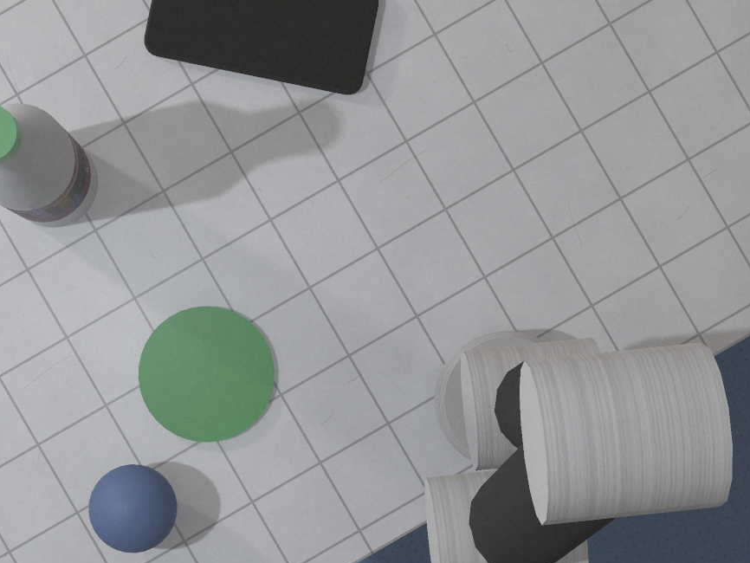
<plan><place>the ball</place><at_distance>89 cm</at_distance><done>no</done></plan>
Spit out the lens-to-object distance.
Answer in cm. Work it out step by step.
Actual size ~ 5.6 cm
Edge pixels: (88, 508), (177, 508)
Size in the image = 177 - 88 = 89 px
Focal length ~ 1690 px
Depth = focal length * actual size / size in the image = 1690 * 5.6 / 89 = 106.3 cm
